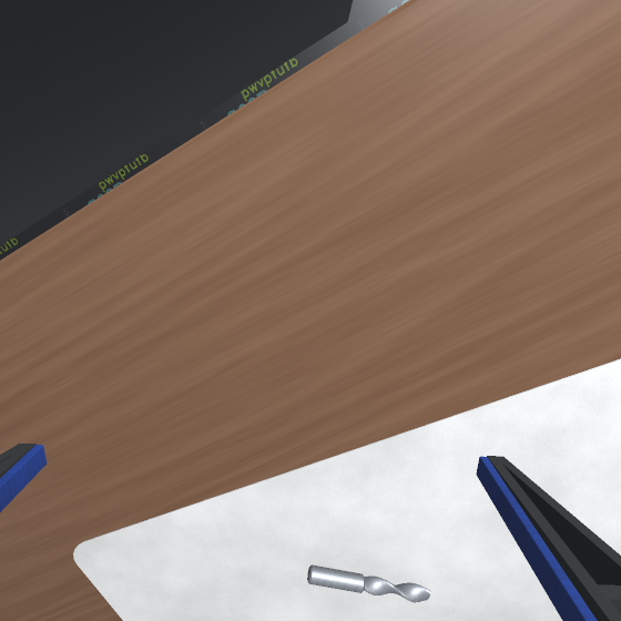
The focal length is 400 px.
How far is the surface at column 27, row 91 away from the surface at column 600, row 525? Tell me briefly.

Approximately 543 mm.

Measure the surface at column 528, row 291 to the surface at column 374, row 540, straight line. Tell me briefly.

I'd say 170 mm.

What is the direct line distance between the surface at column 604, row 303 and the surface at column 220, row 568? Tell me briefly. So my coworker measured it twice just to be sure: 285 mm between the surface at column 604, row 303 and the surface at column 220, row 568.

Straight line: 285 mm.

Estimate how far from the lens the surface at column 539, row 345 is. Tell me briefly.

215 mm from the camera.

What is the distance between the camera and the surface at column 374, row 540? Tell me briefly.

Depth: 259 mm.

